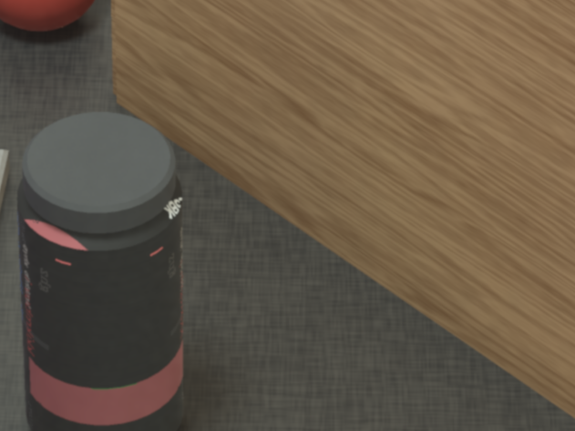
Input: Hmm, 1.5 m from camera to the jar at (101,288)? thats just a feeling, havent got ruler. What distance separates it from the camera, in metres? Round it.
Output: Estimated at 1.7 m.
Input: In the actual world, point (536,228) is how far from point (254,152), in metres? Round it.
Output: Just about 0.2 m.
